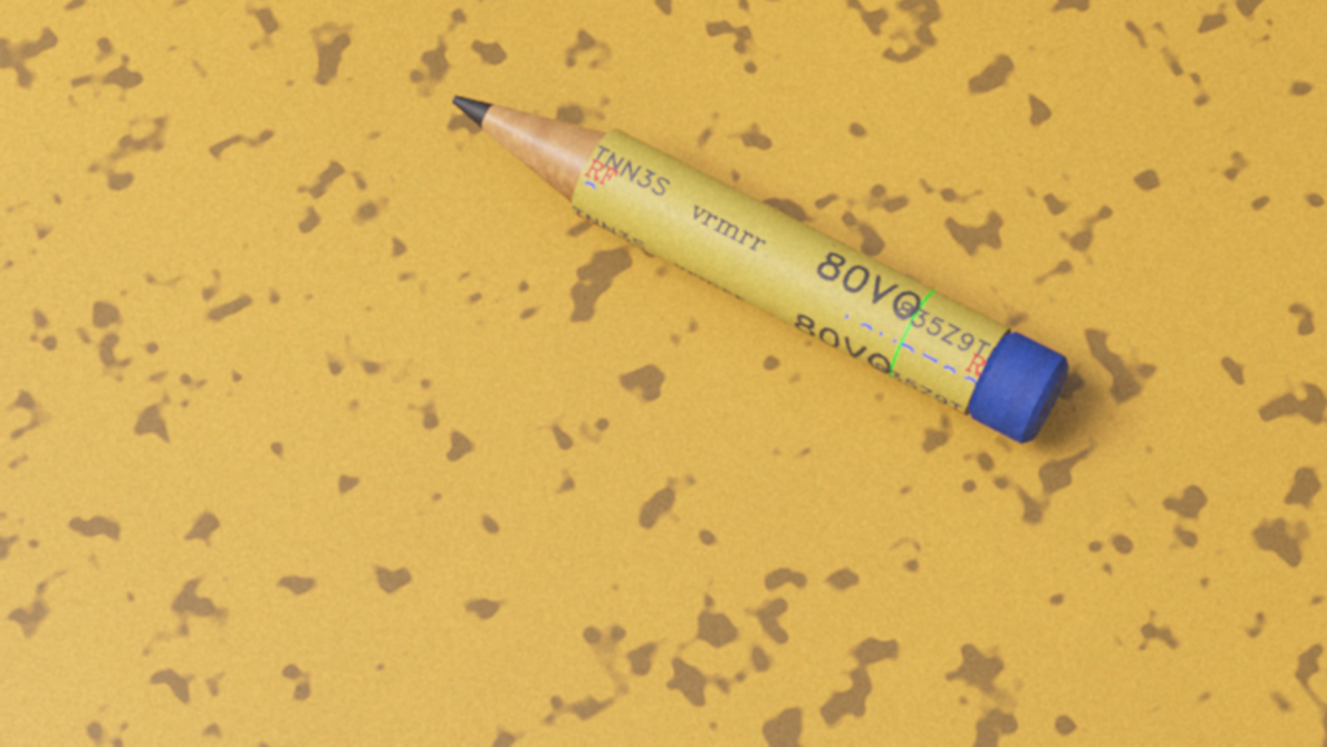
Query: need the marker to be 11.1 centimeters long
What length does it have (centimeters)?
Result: approx. 10.1 cm
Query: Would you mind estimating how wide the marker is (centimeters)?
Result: approx. 1.4 cm
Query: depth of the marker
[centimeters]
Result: approx. 50.2 cm
